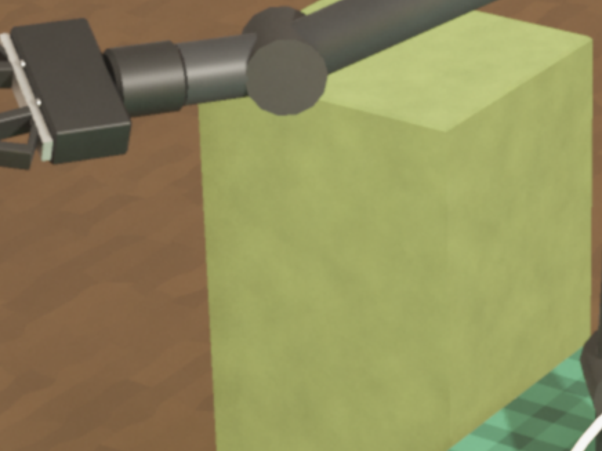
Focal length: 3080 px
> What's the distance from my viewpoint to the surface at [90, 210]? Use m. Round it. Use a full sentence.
Measured from the camera, the surface at [90, 210] is 4.7 m away.
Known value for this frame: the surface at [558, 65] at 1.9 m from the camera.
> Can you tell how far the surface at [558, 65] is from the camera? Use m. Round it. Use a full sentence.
Measured from the camera, the surface at [558, 65] is 1.9 m away.
